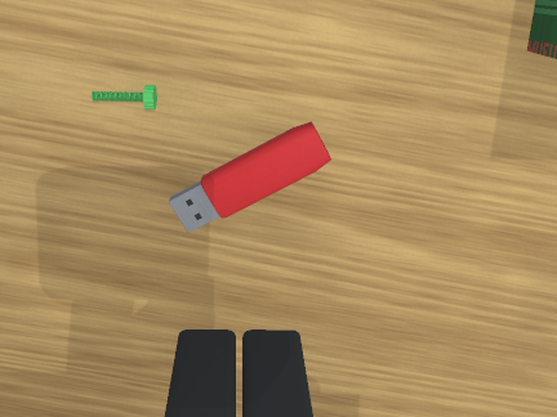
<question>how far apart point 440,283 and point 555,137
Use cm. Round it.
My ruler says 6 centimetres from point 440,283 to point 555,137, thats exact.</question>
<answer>6 centimetres</answer>
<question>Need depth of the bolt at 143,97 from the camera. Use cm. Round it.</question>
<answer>18 centimetres</answer>
